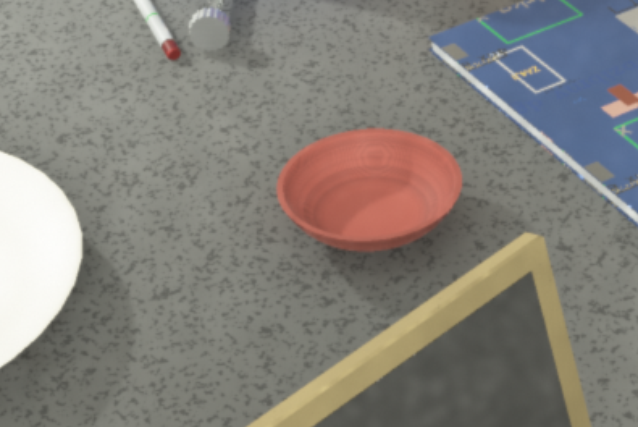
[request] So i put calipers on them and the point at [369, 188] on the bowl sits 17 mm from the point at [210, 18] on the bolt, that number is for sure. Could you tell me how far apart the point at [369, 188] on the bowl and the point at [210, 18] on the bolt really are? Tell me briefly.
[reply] Roughly 17.1 cm. The 17 mm figure must have the wrong number or unit.
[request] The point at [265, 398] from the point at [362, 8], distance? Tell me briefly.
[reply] Just about 33.7 cm.
